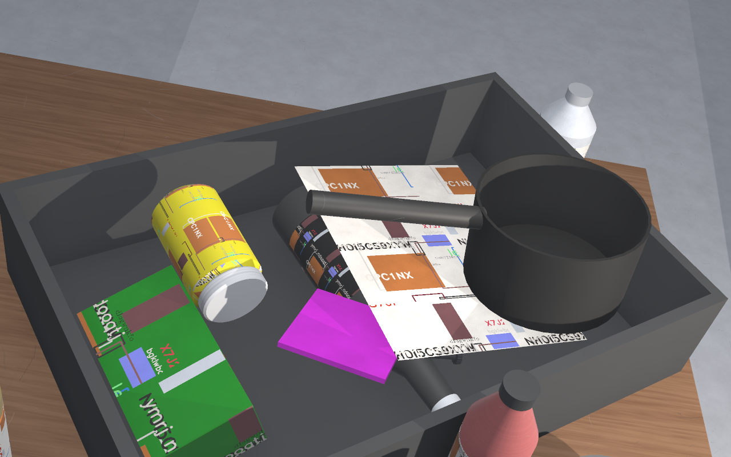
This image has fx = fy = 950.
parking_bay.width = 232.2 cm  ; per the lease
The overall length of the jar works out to 13.3 cm.
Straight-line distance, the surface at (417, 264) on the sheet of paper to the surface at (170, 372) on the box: 27.6 cm.
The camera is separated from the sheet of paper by 96 cm.
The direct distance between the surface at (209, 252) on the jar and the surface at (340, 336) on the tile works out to 14.1 cm.
